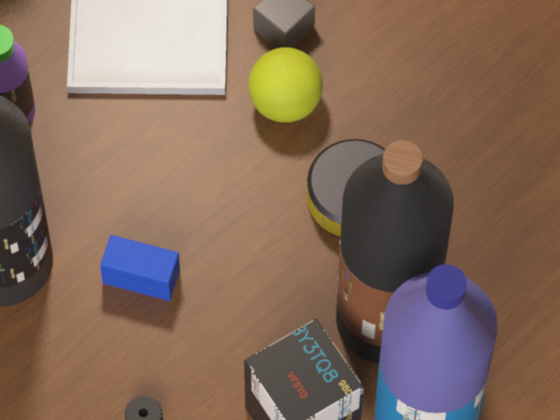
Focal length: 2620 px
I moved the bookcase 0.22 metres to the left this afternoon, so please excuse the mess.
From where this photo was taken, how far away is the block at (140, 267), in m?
2.25
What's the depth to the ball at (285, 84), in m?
2.3
